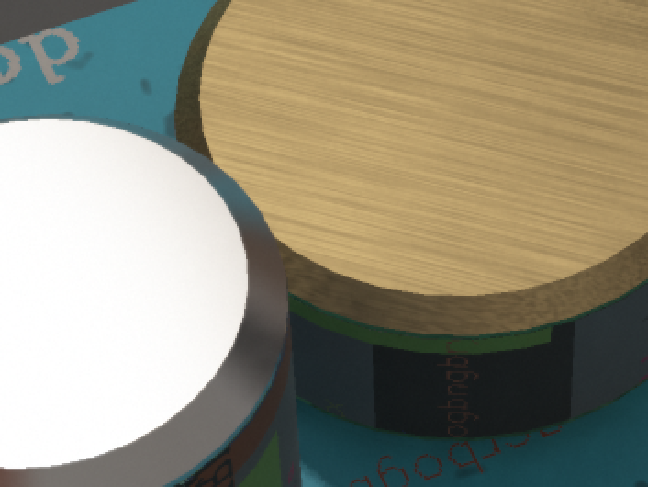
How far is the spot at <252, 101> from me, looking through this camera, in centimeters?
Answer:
48.2cm
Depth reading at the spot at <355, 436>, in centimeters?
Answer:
48.8cm
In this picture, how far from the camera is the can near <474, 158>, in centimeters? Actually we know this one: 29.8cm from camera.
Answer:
29.8cm
